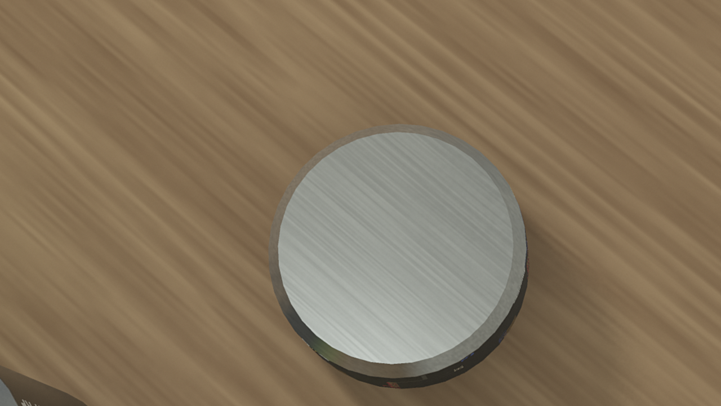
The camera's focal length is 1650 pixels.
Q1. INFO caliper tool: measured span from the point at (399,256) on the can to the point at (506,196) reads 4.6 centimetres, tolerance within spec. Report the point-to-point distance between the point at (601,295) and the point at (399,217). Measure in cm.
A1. Around 8.8 centimeters

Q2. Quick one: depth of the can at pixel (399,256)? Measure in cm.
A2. Around 61.7 centimeters

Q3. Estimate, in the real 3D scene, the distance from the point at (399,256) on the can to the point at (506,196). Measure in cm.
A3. 4.6 centimeters

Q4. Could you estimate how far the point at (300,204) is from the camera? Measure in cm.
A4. Around 62.7 centimeters

